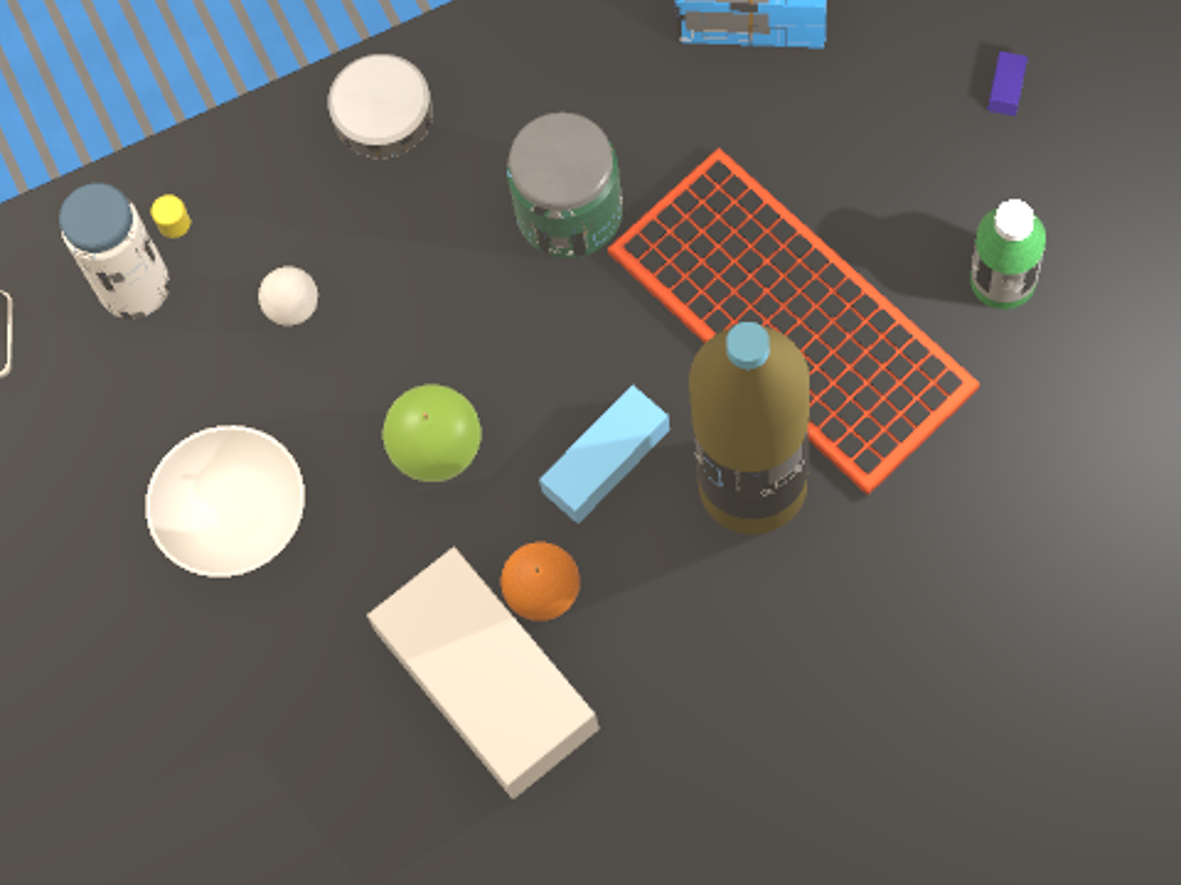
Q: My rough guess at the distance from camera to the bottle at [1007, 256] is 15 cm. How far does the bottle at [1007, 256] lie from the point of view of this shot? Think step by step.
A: Physical size ≈ 5.3 cm
Endpoints: (974, 248), (1040, 259)
Apparent size = √((1040 - 974)² + (259 - 248)²) = 67 px
Focal length ≈ 2800 px
Depth = focal length · physical size / apparent size = 2800 · 5.3 / 67 = 221.5 cm
